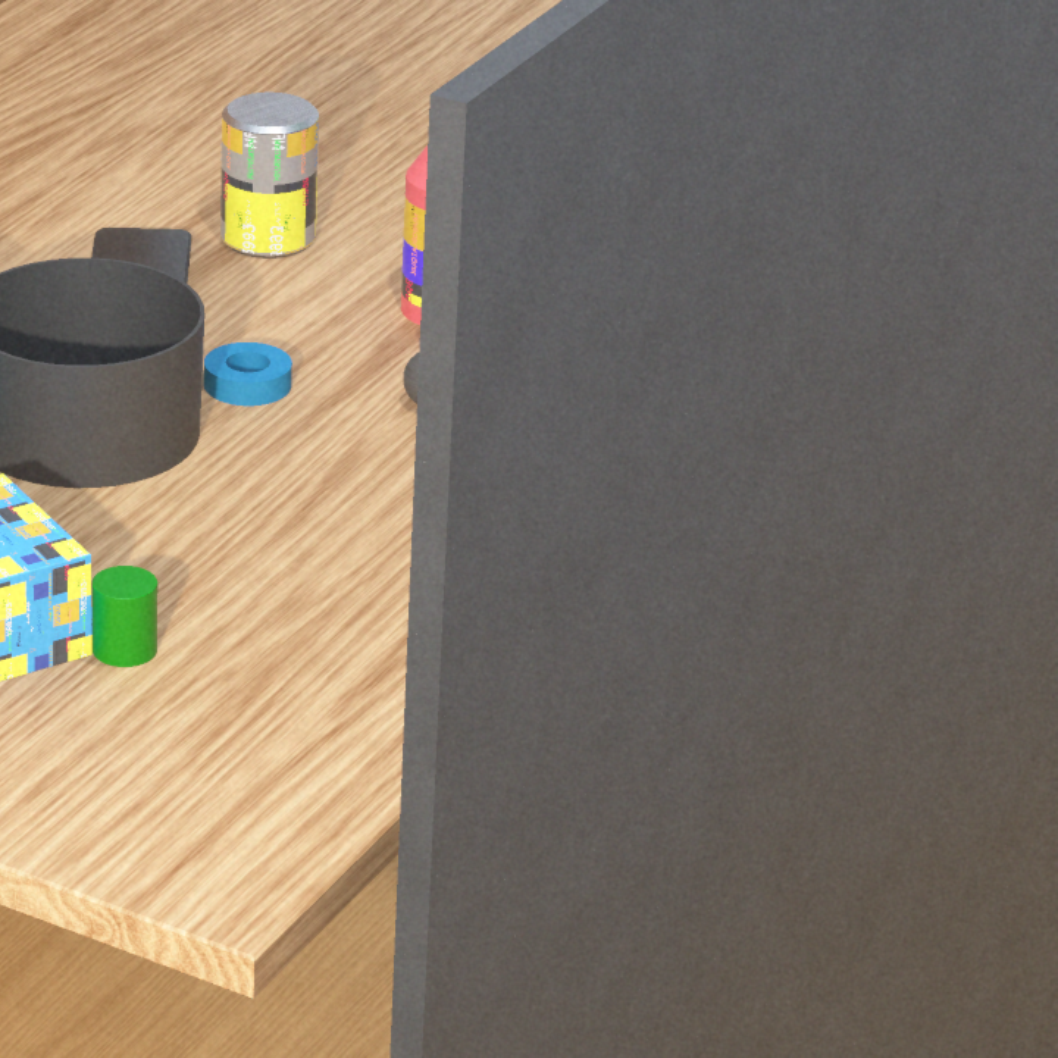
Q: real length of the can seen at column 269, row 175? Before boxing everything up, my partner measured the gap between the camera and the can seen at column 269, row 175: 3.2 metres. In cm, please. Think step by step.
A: Distance from the camera = 320.0 cm, as given
Edges: (267, 258), (271, 93)
Span in the image = √((271 - 267)² + (258 - 93)²) = 165 px
Focal length ≈ 3920 px
Actual span = distance from the camera × span in the image / focal length = 320.0 × 165 / 3920 = 13.5 cm
